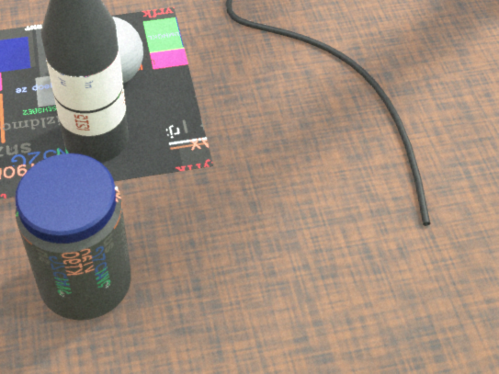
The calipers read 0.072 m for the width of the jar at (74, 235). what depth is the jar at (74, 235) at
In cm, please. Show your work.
True size = 7.2 cm (from the question)
Edge pixels: (27, 252), (123, 221)
Apparent size = sqrt((123 - 27)^2 + (252 - 221)^2) = 101 px
Focal length: about 840 px
Depth = focal length * true size / apparent size = 840 * 7.2 / 101 = 59.9 cm
